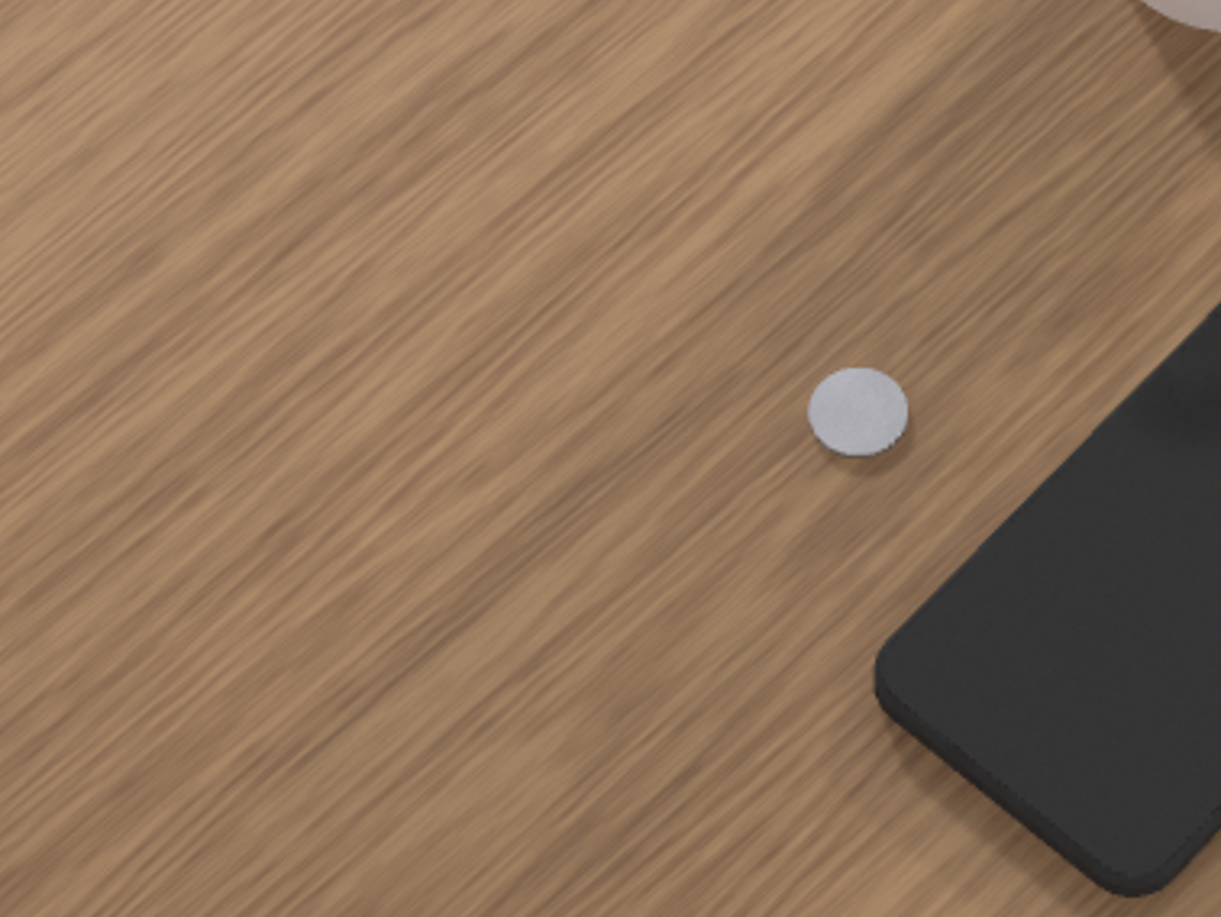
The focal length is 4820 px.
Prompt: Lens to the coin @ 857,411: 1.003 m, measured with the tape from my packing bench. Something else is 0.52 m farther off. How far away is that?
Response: 1.523 m

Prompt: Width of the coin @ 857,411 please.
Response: Approximately 0.02 m

